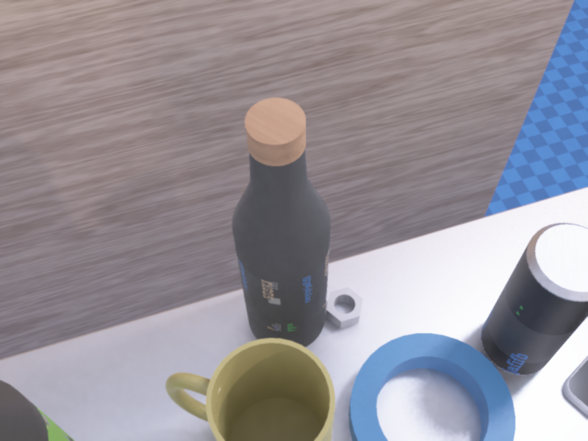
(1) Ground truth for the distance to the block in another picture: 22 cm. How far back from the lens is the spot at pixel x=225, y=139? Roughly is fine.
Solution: Roughly 74 cm
